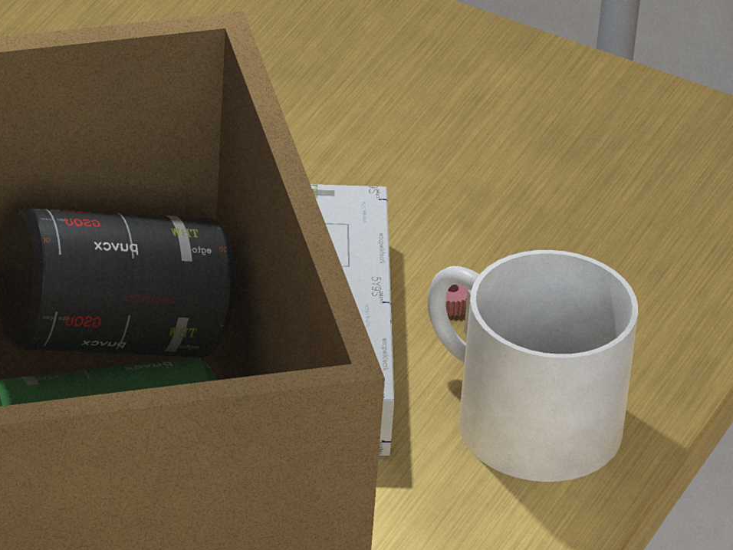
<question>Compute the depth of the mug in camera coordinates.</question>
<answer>2.4 meters.</answer>
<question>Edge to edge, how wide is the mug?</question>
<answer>0.09 meters.</answer>
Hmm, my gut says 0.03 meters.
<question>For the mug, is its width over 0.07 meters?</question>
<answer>Yes.</answer>
